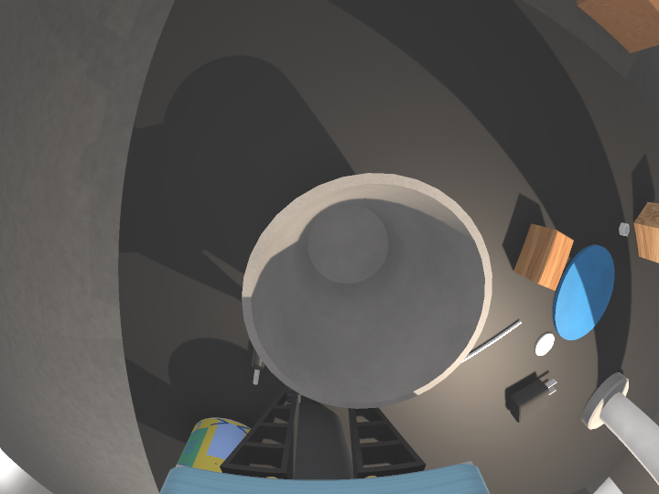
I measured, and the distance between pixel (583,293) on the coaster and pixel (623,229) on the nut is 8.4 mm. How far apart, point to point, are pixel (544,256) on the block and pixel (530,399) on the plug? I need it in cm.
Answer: 14.9 cm
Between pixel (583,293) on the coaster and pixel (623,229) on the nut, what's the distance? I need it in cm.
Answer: I think there's been a mix-up: it looks like 8.4 cm, not 8.4 mm.
